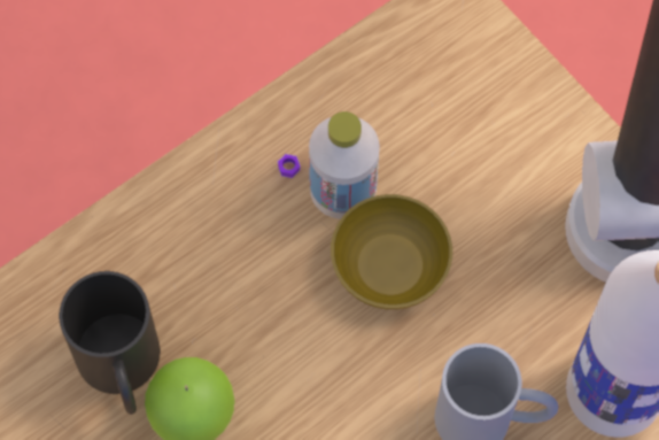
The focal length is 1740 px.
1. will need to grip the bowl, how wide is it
Approximately 0.11 m
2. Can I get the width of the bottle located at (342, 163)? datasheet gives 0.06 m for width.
0.06 m
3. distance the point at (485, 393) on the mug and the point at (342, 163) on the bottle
Approximately 0.24 m
